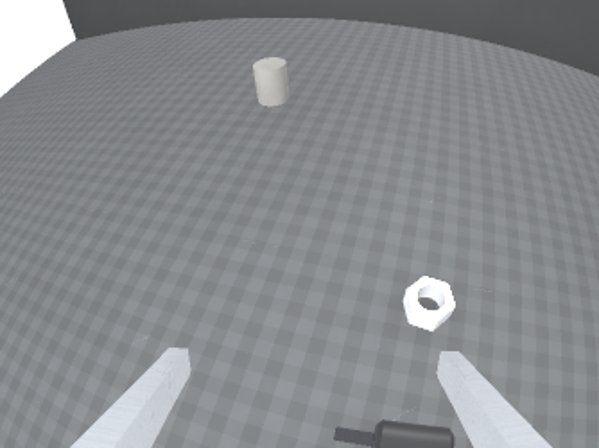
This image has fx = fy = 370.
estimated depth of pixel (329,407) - 171 mm
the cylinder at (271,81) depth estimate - 338 mm
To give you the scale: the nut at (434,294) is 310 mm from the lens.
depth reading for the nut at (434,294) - 310 mm
